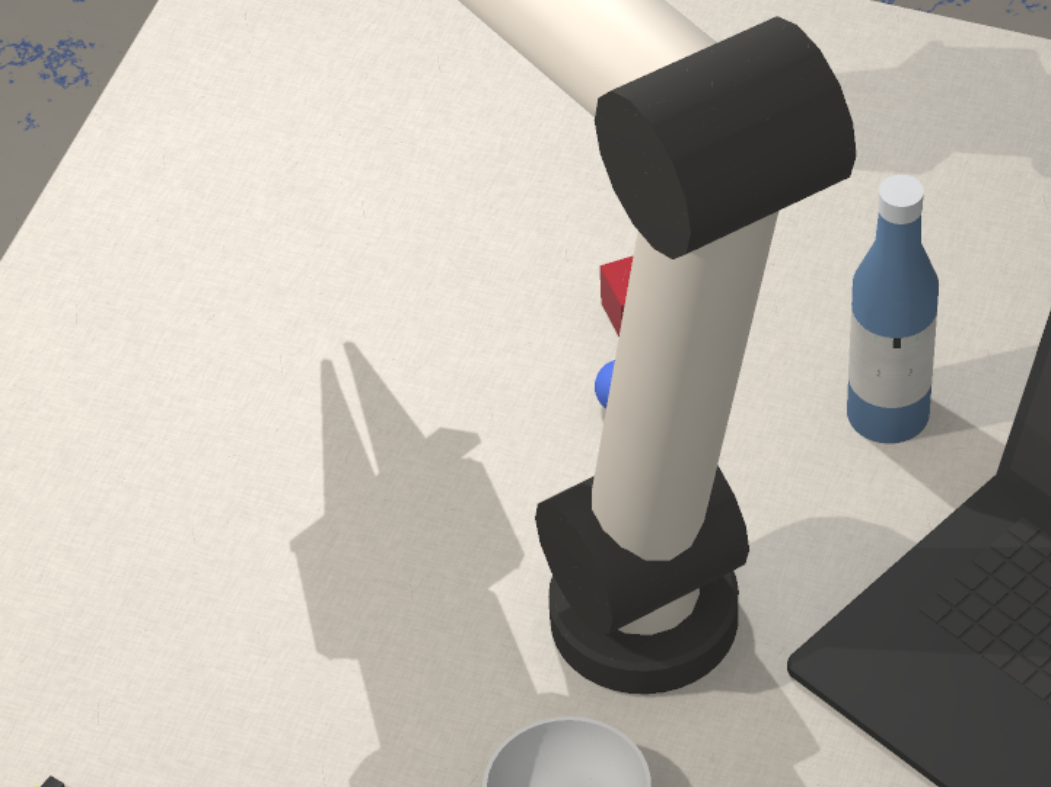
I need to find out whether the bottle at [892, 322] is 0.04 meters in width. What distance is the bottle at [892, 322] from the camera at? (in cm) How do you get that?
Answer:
Real size ≈ 5.8 cm
Edges: (851, 306), (935, 311)
Size in the image = √((935 - 851)² + (311 - 306)²) = 84 px
Focal length ≈ 3470 px
Depth = focal length · real size / size in the image = 3470 · 5.8 / 84 = 239.6 cm
